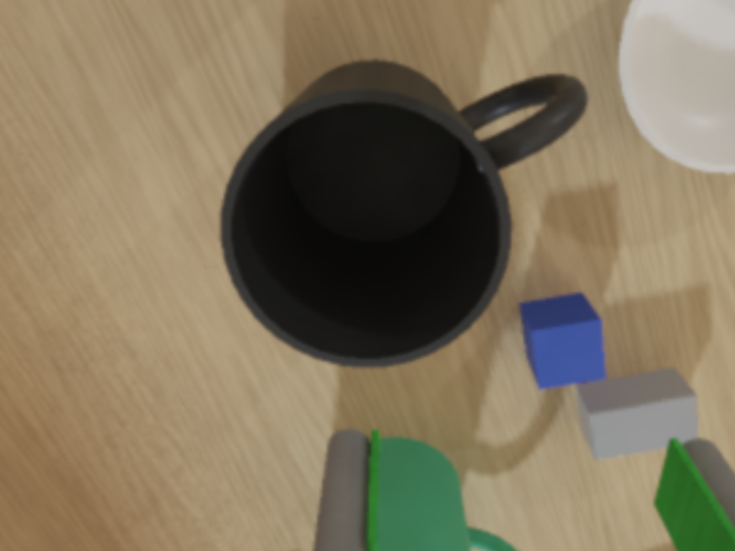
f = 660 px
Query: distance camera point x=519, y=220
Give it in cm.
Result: Roughly 28.6 cm.
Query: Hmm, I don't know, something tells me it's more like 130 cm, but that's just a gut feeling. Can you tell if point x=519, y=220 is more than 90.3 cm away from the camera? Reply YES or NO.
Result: NO.
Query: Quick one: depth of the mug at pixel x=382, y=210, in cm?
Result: Roughly 28.2 cm.
